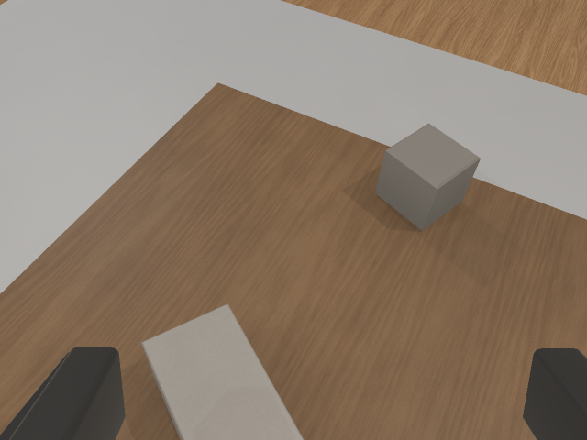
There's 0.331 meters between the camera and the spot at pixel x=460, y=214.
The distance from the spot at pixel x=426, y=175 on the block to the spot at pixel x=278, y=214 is 0.088 meters.
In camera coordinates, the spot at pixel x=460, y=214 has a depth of 0.331 meters.
